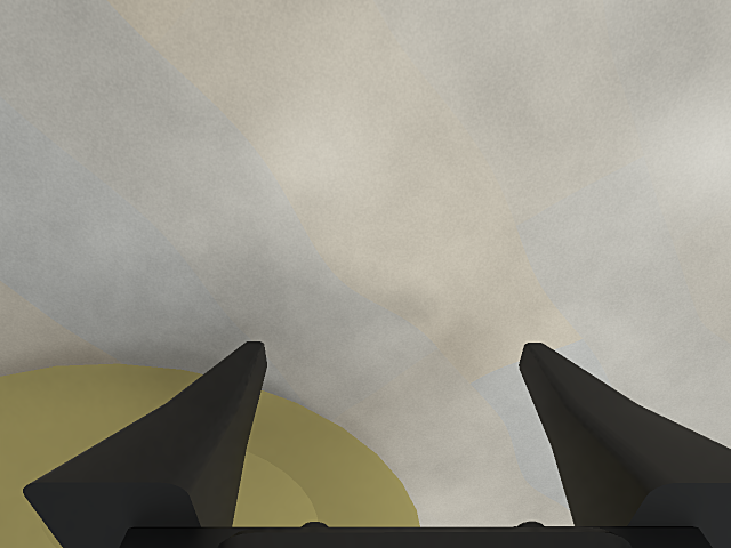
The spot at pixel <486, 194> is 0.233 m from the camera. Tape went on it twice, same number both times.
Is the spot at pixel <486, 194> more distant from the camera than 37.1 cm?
No.
